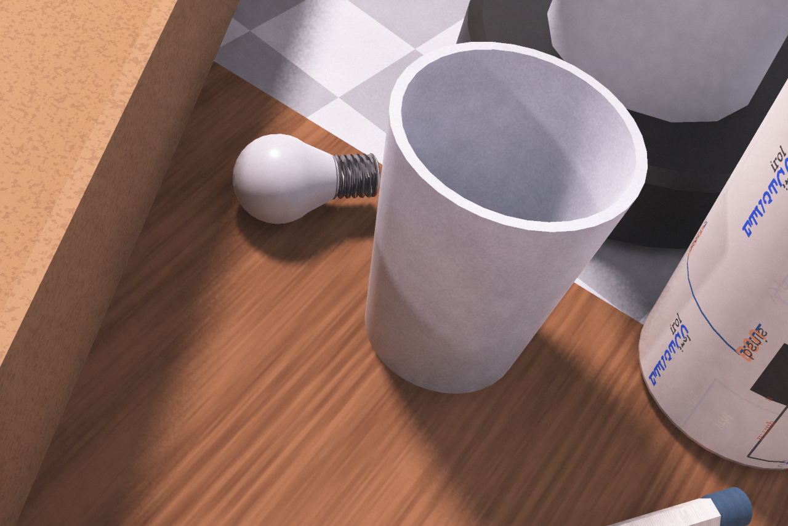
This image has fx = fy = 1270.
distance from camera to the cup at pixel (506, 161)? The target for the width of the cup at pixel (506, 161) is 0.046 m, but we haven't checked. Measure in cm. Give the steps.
Physical span ≈ 6.1 cm
Edges: (384, 143), (572, 283)
Span in pixels = sqrt((572 - 384)^2 + (283 - 143)^2) = 234 px
Depth = focal length * physical span / span in pixels = 1270 * 6.1 / 234 = 33.1 cm
